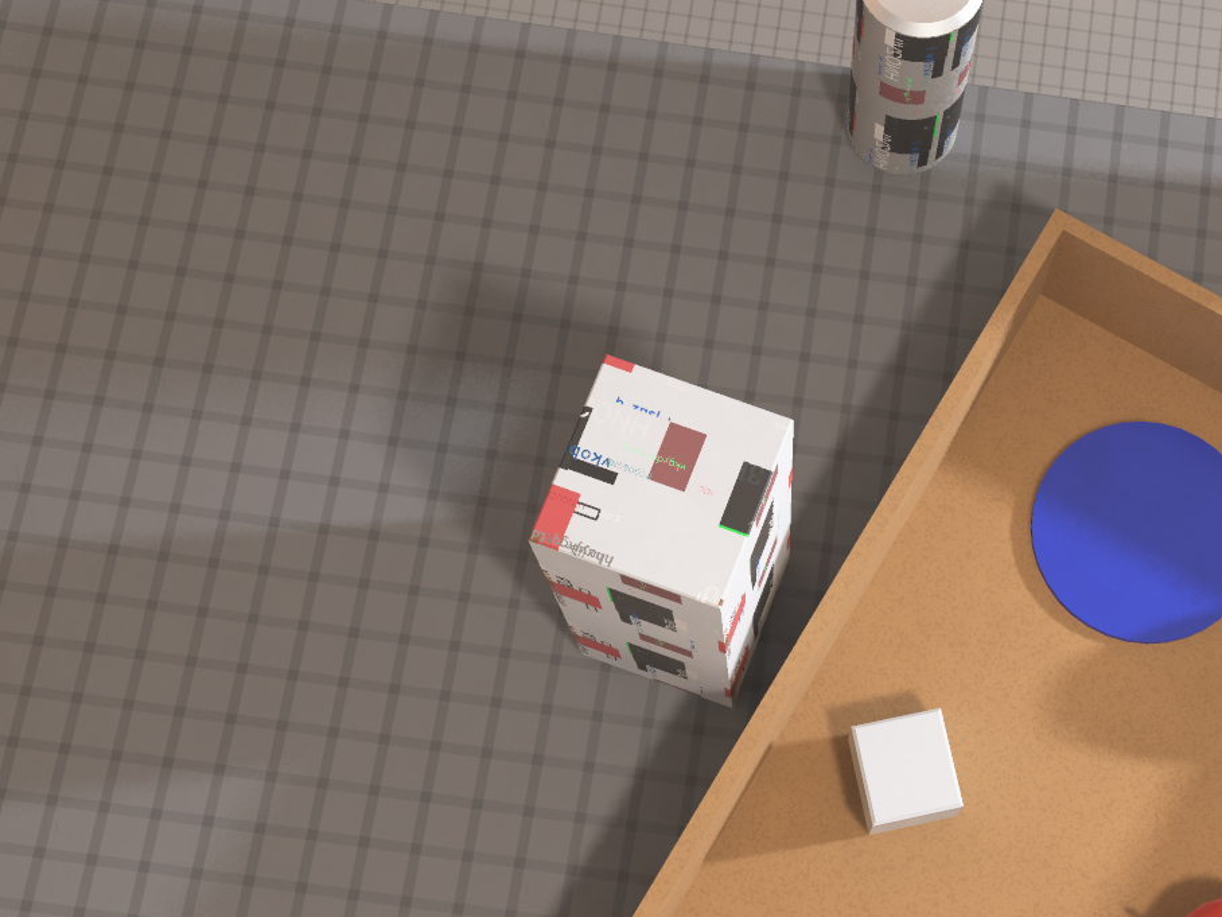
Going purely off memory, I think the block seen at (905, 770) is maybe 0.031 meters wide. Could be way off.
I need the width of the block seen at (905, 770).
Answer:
~0.04 meters
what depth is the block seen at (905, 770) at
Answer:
~0.784 meters
